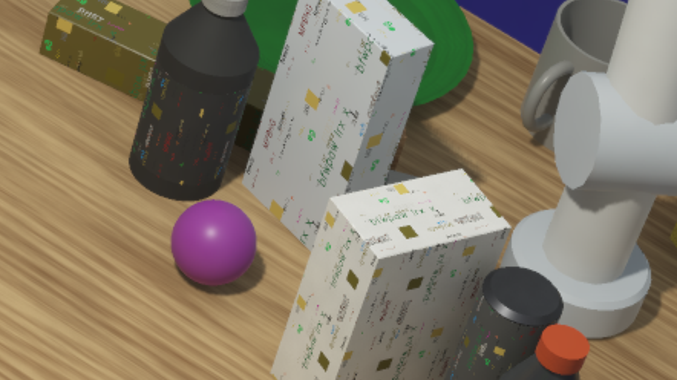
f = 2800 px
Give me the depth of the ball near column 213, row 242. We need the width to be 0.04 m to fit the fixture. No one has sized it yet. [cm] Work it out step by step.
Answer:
Real size ≈ 5.5 cm
Opposite edges: (183, 212), (243, 272)
Size in pixels = √((243 - 183)² + (272 - 212)²) = 85 px
Depth = focal length × real size / size in pixels = 2800 × 5.5 / 85 = 181.2 cm
